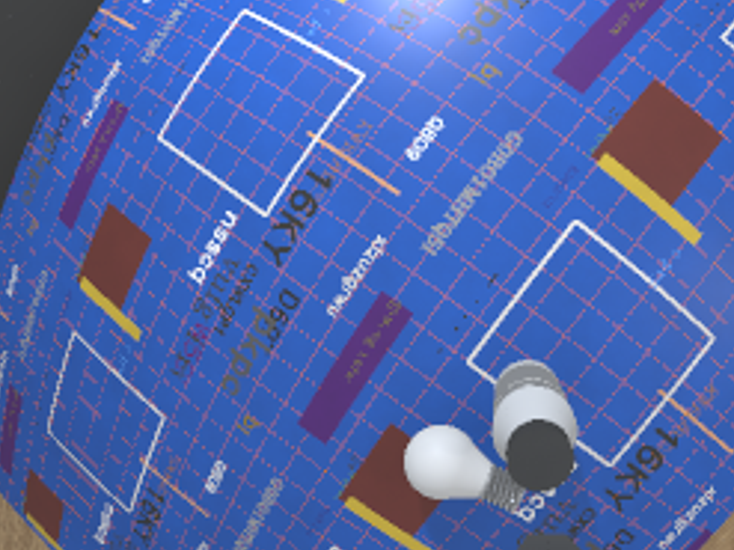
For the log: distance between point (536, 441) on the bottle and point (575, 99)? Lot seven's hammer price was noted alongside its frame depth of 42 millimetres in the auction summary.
~224 millimetres

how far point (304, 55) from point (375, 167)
~106 millimetres

